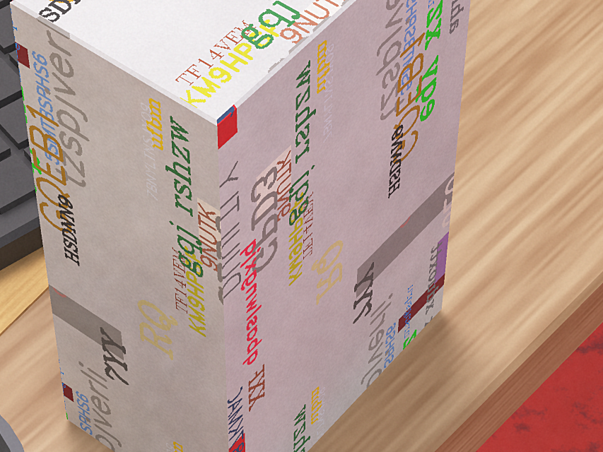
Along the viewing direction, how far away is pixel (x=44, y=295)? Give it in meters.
0.65
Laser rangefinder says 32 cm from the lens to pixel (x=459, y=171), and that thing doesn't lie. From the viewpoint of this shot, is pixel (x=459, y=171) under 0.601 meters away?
Yes
